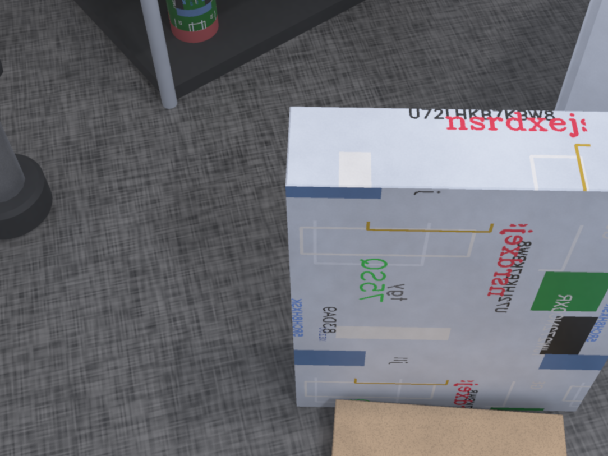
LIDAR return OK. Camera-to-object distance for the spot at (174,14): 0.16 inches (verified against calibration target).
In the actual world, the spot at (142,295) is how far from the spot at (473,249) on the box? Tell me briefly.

About 13.1 inches, straight-line.

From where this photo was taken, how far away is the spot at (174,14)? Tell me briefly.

That 0.16 inches doesn't fit this picture. I'd estimate 32.7 inches.

